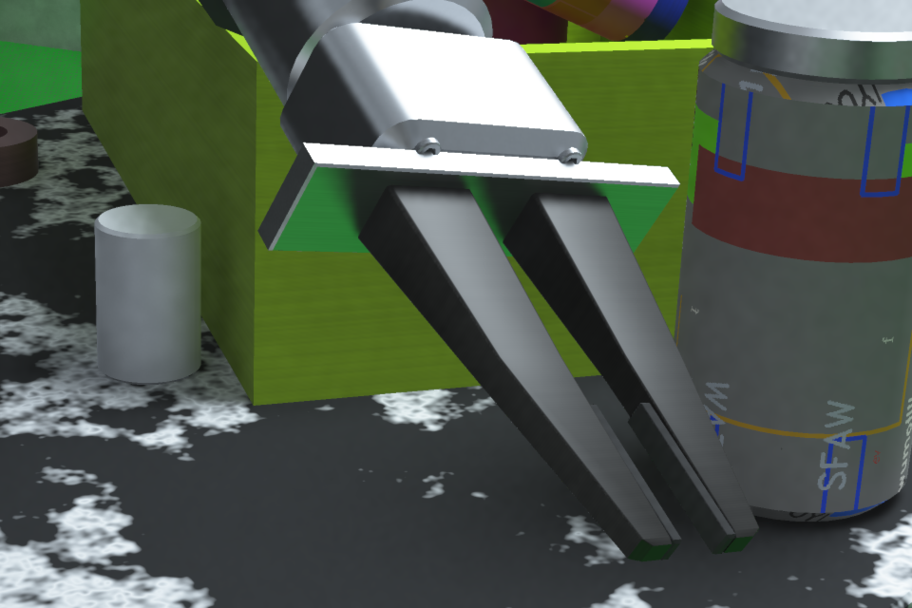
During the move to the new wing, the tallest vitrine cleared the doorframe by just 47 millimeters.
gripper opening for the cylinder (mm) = 36
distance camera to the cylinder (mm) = 656
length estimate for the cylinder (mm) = 63
